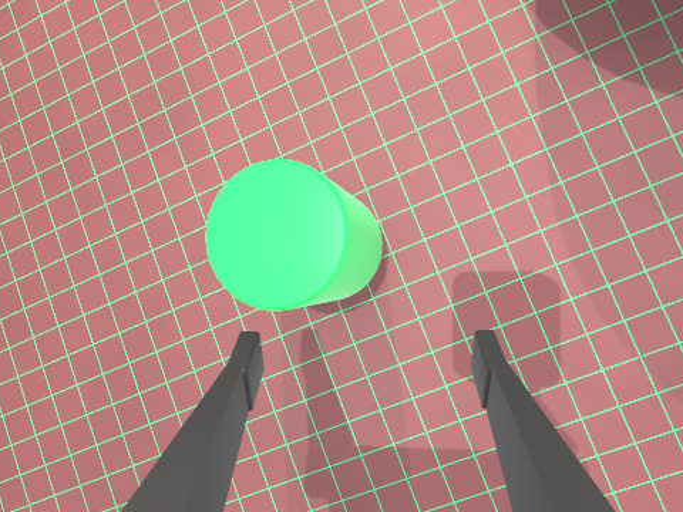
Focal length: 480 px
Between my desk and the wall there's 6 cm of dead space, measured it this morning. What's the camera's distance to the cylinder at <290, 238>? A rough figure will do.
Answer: I'd estimate 15 cm.
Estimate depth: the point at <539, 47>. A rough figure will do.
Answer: 19 cm, roughly.
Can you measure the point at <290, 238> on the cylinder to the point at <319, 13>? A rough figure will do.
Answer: They're about 12 cm apart.
